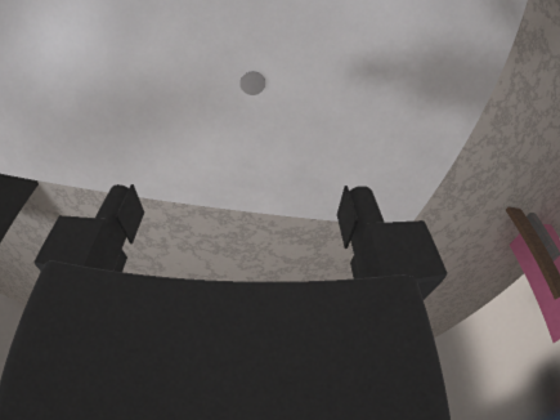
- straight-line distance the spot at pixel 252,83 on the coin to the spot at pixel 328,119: 79 millimeters
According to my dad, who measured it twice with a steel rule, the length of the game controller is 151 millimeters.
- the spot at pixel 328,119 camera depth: 244 millimeters
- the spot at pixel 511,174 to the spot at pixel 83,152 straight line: 2243 millimeters
